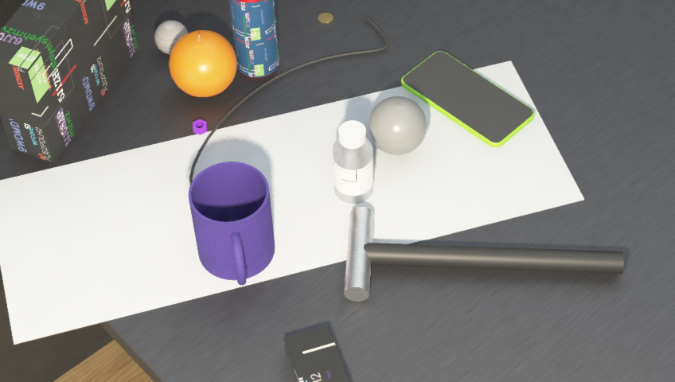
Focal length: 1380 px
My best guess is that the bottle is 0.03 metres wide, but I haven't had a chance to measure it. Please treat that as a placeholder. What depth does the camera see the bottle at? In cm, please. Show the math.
Actual size: about 4.4 cm
Opposite edges: (333, 161), (372, 161)
Size in the image = 372 - 333 = 39 px
Depth = focal length * actual size / size in the image = 1380 * 4.4 / 39 = 155.7 cm
